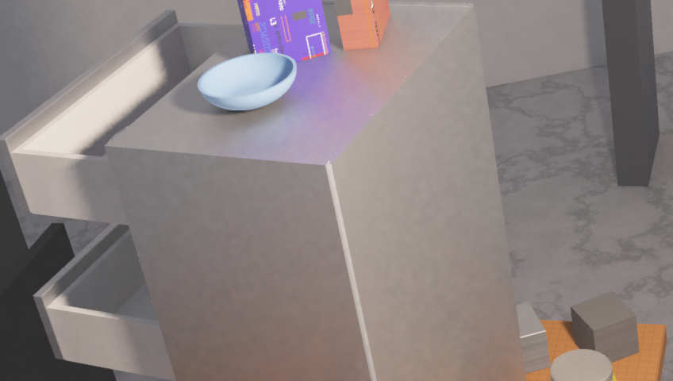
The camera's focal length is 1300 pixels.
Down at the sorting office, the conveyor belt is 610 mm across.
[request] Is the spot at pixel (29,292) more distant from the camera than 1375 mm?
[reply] Yes
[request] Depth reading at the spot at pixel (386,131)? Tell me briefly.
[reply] 1199 mm.
